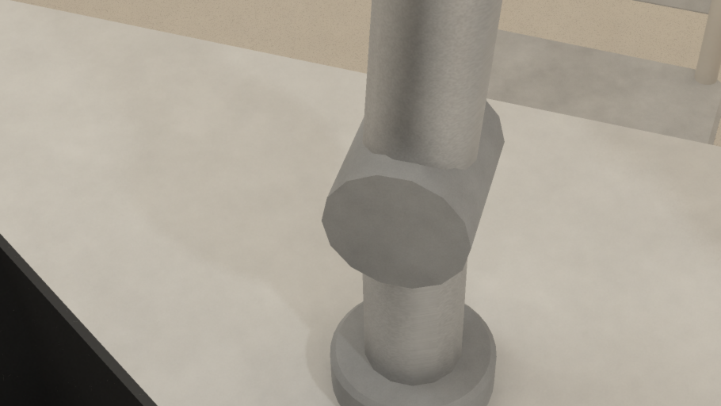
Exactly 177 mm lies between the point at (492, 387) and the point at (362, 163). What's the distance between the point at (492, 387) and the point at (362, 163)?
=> 177 mm
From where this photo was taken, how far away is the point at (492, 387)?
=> approximately 605 mm
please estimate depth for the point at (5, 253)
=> approximately 458 mm
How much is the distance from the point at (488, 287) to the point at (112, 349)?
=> approximately 219 mm
